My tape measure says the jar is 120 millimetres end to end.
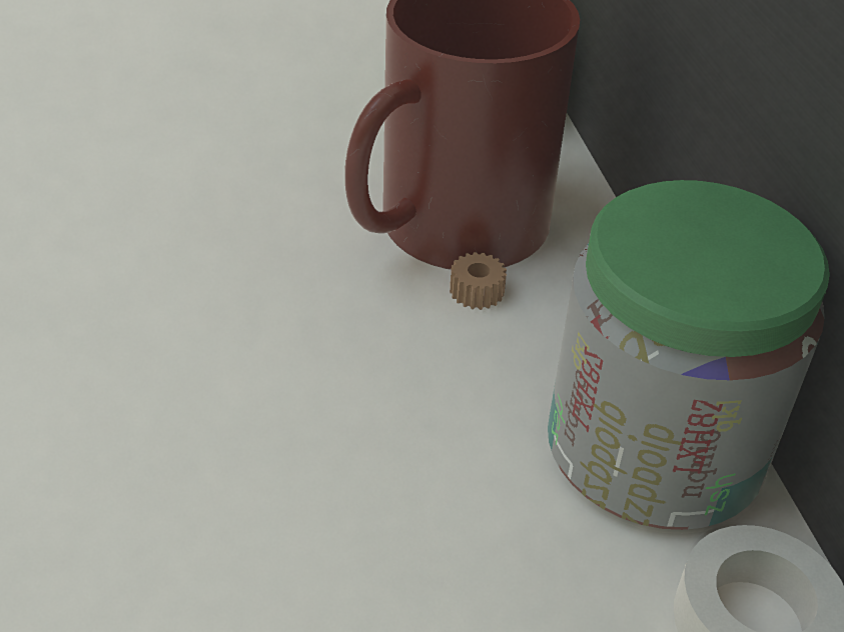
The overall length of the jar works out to 120 millimetres.
